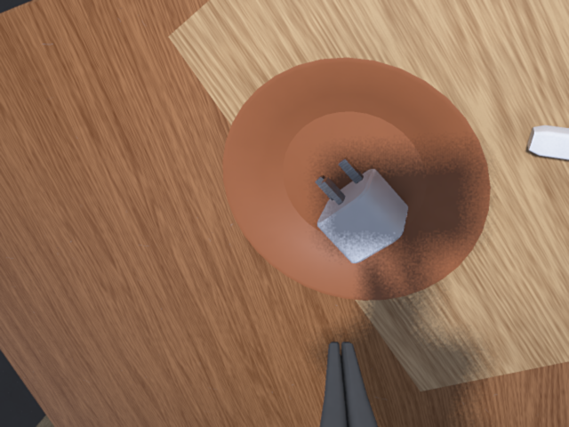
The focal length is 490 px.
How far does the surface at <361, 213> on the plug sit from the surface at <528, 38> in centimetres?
13.3
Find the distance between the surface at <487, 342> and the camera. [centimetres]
37.7
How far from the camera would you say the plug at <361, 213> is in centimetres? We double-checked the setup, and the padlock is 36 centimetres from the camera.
30
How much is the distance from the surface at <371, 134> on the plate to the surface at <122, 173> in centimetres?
21.7
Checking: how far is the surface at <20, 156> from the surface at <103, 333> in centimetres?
21.2
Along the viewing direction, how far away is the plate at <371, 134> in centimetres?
32
